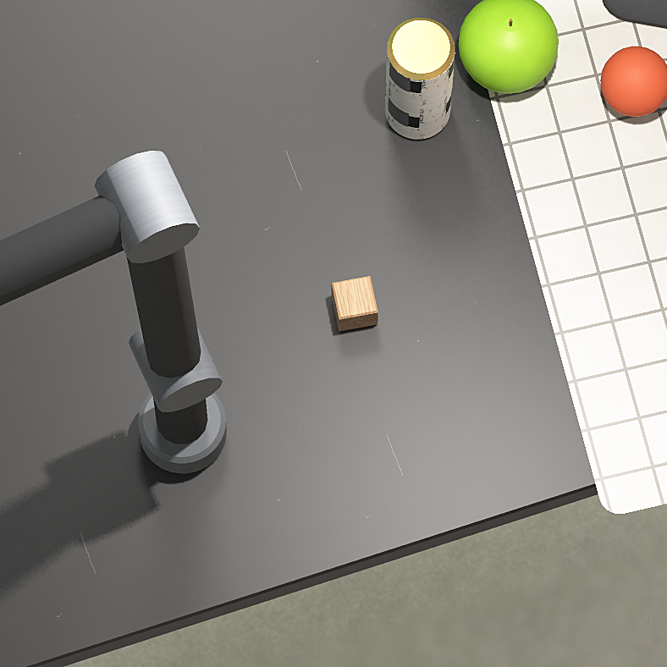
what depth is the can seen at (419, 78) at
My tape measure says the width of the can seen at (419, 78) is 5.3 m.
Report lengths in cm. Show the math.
5.3 m can't be right, so I'll go by the picture.
Physical span ≈ 5.2 cm
Endpoints: (385, 77), (452, 80)
Apparent span = √((452 − 385)² + (80 − 77)²) = 67 px
Focal length ≈ 4060 px
Distance = focal length × physical span ÷ apparent span = 4060 × 5.2 ÷ 67 = 315.1 cm
